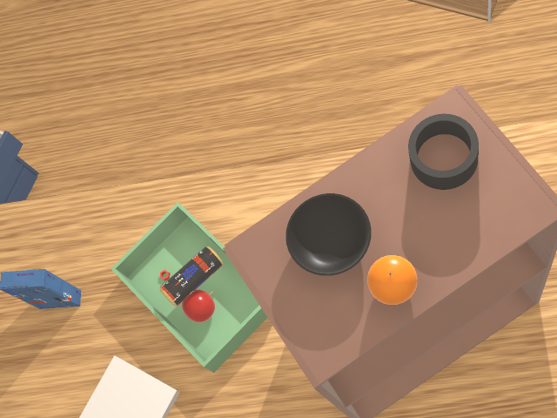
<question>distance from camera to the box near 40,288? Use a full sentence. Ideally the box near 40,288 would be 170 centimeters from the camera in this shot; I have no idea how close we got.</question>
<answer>The box near 40,288 is at a depth of 175 centimeters.</answer>
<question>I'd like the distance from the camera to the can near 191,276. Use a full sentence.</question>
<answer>Measured from the camera, the can near 191,276 is 176 centimeters away.</answer>
